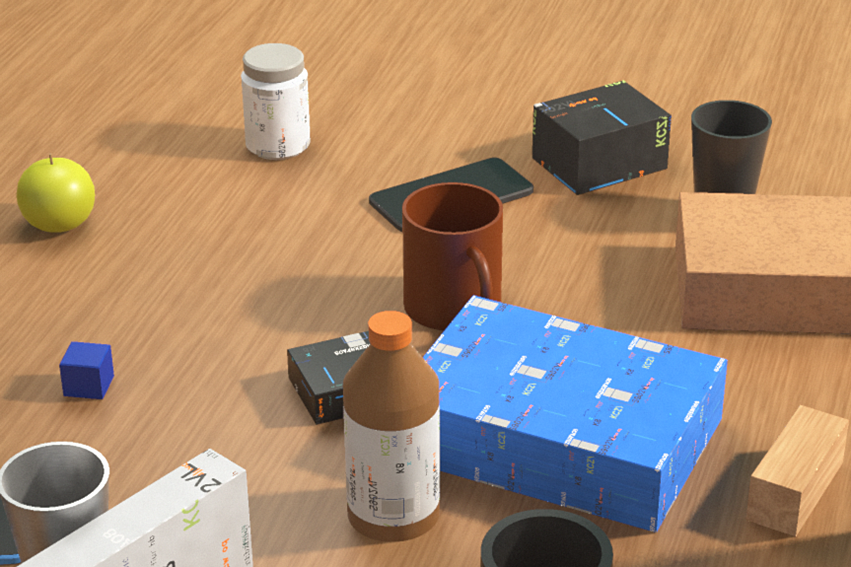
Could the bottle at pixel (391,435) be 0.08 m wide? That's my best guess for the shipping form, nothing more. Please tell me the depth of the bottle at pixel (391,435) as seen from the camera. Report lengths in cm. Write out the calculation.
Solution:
True size: about 6.6 cm
Edge pixels: (344, 427), (438, 425)
Size in the image = sqrt((438 - 344)^2 + (427 - 425)^2) = 94 px
Focal length: about 1990 px
Depth = focal length * true size / size in the image = 1990 * 6.6 / 94 = 139.7 cm
